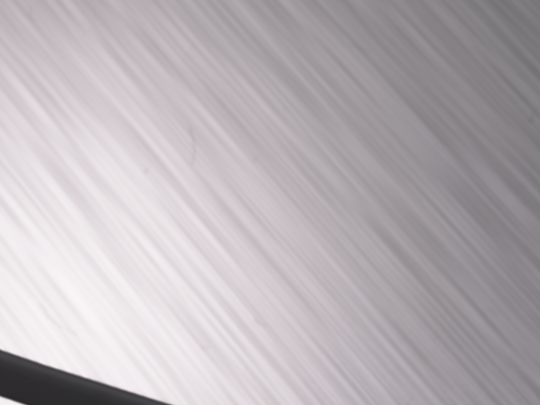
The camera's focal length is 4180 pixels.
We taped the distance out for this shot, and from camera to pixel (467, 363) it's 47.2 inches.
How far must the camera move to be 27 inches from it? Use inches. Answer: 20.2 inches.
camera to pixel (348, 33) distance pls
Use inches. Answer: 51.1 inches.
